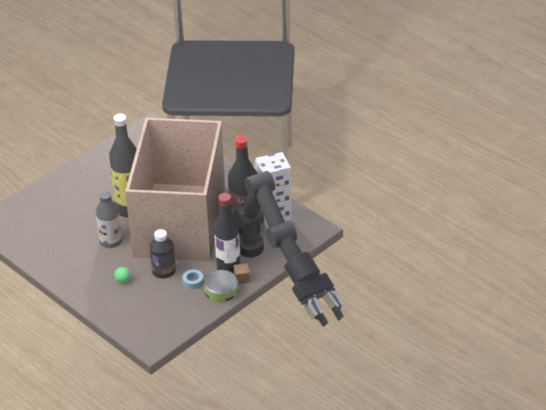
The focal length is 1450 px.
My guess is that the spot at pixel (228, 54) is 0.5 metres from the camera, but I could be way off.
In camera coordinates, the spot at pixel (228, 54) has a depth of 5.13 metres.
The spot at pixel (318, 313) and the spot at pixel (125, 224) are 0.7 metres apart.
